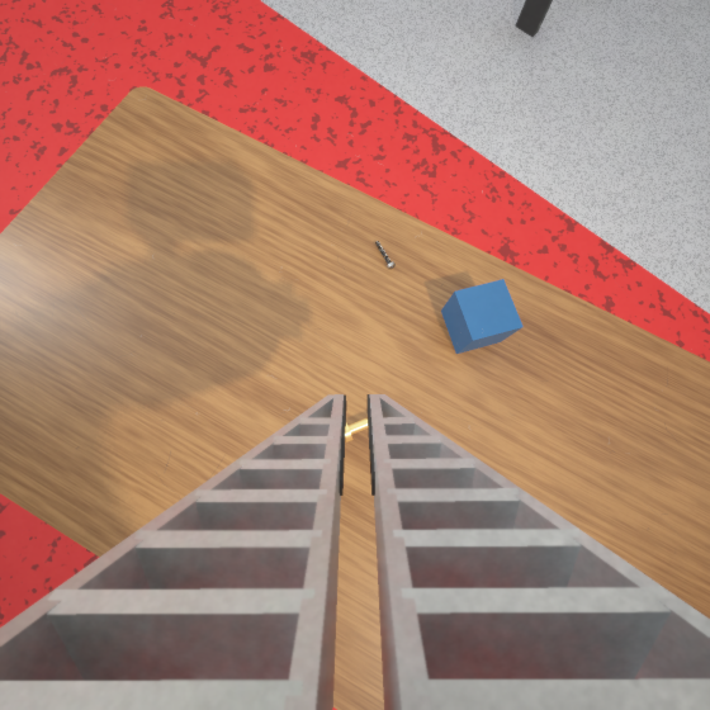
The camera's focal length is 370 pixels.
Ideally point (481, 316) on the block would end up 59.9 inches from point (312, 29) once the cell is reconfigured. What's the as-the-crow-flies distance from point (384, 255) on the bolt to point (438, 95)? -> Approx. 56.6 inches
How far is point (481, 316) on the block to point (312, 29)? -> Approx. 67.9 inches
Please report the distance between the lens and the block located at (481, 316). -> Approx. 8.1 inches
